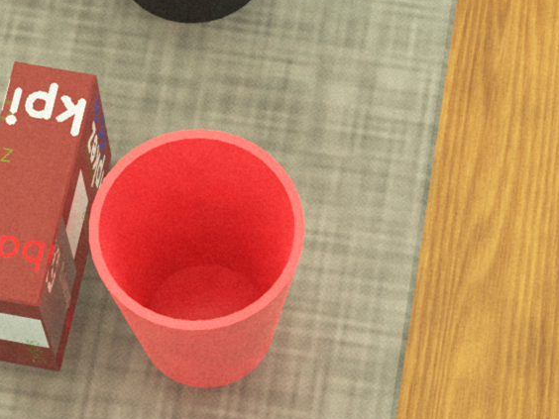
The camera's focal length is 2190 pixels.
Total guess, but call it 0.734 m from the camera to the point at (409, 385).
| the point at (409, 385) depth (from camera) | 1.67 m. |
